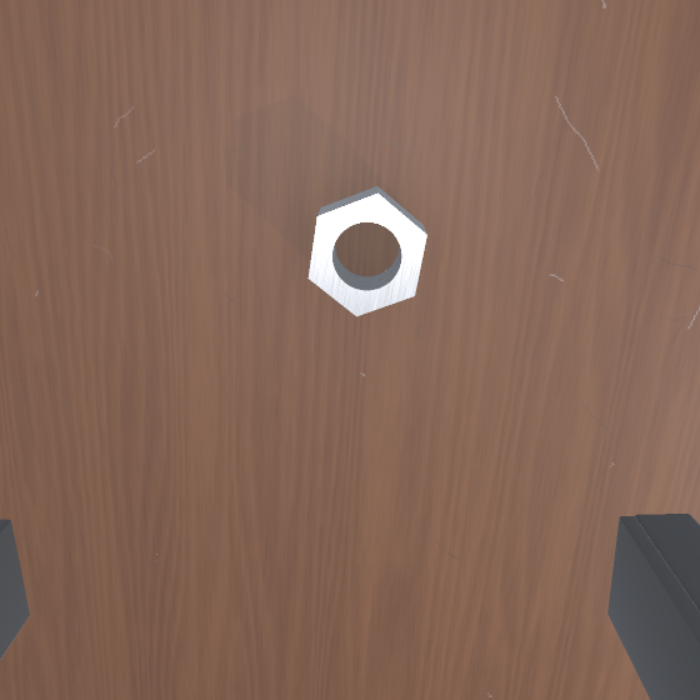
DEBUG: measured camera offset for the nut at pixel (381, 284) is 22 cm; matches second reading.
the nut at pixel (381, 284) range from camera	22 cm
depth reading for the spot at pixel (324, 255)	21 cm
